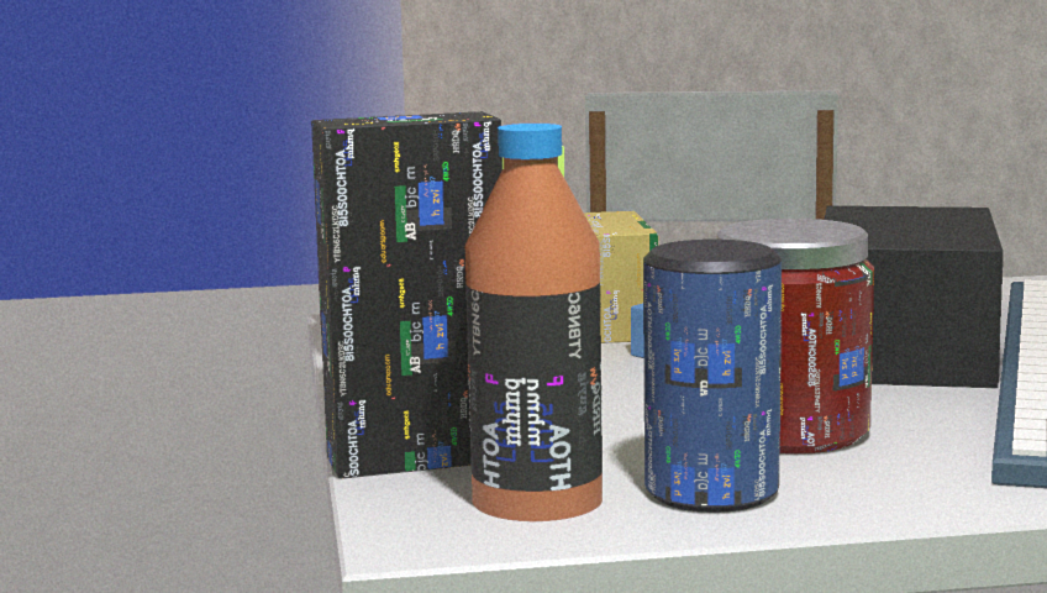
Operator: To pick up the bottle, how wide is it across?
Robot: 6 cm.
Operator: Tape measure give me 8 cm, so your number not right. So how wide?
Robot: 8 cm.
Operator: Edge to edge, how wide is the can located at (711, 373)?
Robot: 8 cm.
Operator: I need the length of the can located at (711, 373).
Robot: 17 cm.
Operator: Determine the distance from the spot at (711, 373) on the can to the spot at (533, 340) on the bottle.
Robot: 11 cm.
